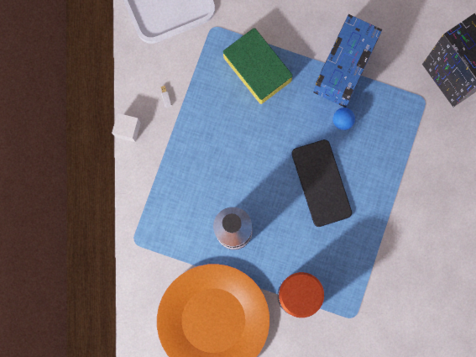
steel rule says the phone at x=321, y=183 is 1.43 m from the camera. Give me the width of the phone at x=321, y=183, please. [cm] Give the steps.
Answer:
Distance from the camera = 143.0 cm (as stated)
Edges: (303, 189), (340, 177)
Size in the image = √((340 − 303)² + (189 − 177)²) = 39 px
Focal length ≈ 800 px
Real size = distance from the camera × size in the image ÷ focal length = 143.0 × 39 ÷ 800 = 7.0 cm
